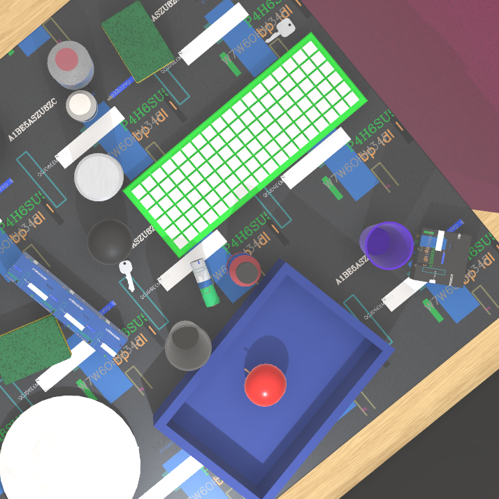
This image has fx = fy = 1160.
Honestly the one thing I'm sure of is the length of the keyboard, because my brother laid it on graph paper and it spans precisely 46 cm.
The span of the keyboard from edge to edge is 17 cm.
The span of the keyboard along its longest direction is 46 cm.
